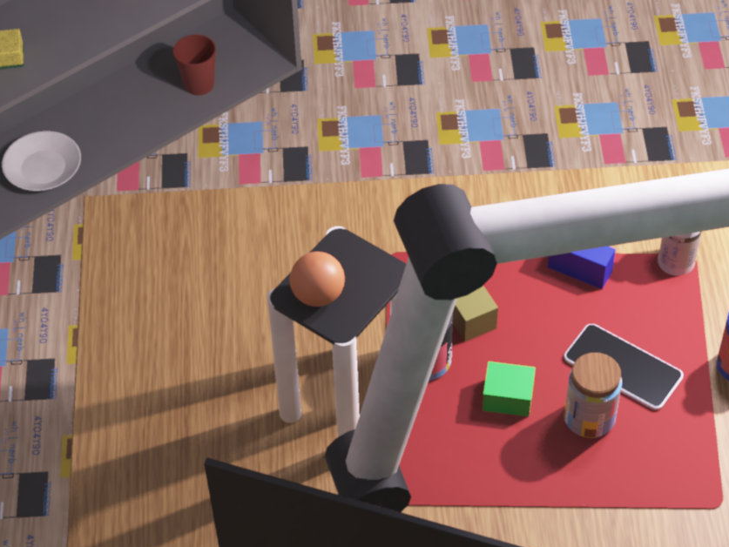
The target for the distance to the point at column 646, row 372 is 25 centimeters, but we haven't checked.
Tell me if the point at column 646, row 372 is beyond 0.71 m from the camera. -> Yes
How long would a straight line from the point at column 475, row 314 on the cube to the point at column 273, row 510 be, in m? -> About 0.68 m
